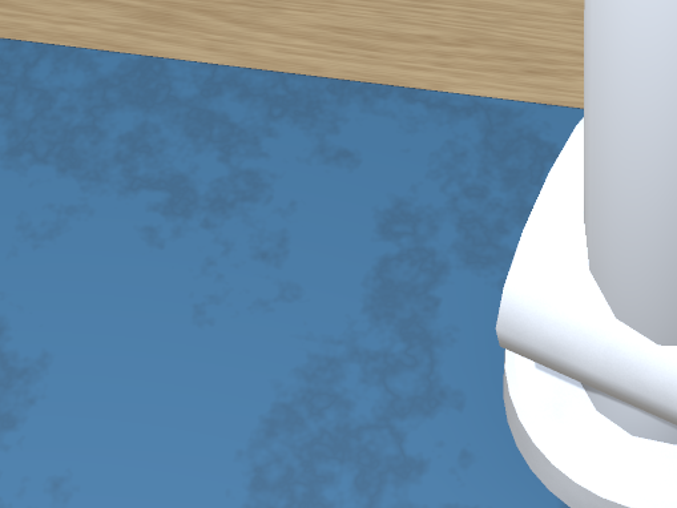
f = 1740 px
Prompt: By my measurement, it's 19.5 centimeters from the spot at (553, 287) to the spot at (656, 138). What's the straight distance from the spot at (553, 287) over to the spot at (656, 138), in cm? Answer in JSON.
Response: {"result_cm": 19.5}

